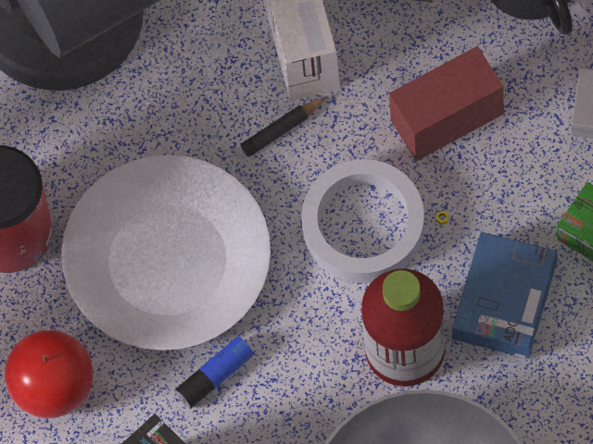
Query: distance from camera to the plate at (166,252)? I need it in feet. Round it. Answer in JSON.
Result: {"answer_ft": 14}
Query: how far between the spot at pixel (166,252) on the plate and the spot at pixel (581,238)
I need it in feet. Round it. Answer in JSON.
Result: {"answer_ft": 1}
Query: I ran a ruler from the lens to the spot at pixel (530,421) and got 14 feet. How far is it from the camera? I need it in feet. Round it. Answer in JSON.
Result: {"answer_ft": 14}
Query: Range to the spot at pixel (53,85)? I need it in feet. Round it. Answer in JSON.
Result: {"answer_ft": 14}
